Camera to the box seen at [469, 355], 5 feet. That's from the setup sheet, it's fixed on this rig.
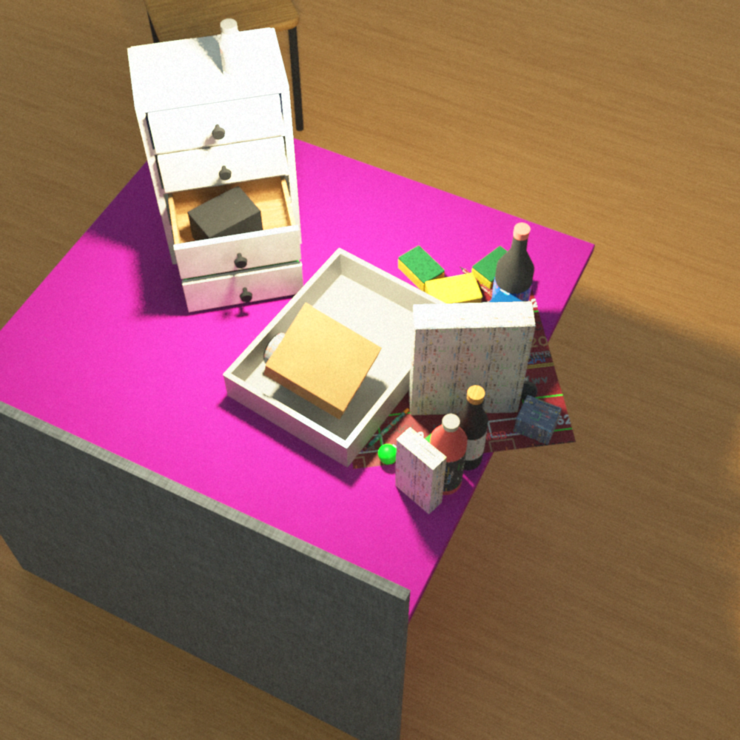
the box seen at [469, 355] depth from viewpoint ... 5 feet
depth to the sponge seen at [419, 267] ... 6 feet
